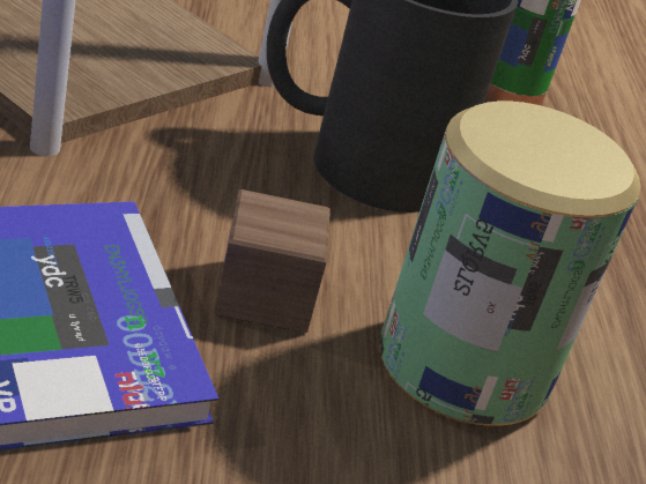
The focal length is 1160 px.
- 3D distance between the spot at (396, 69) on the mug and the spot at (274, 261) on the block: 0.124 metres
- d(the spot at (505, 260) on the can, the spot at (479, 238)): 0.012 metres
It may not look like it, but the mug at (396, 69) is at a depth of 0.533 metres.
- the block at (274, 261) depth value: 0.462 metres
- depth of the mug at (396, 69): 0.533 metres
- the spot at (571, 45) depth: 0.794 metres
